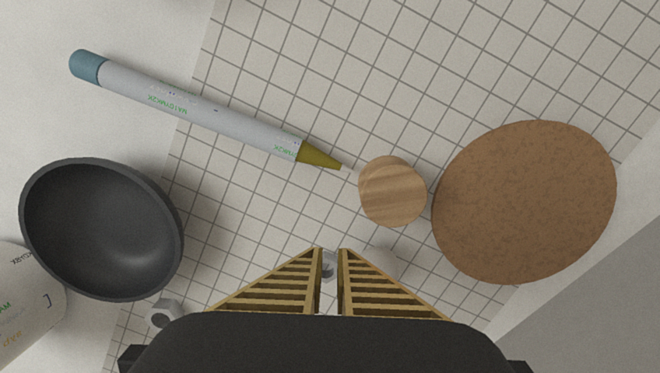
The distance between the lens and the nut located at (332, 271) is 18cm.
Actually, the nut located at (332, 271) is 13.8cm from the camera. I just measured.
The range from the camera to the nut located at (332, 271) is 13.8cm.
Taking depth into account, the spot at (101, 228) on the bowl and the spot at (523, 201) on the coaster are 19.2cm apart.
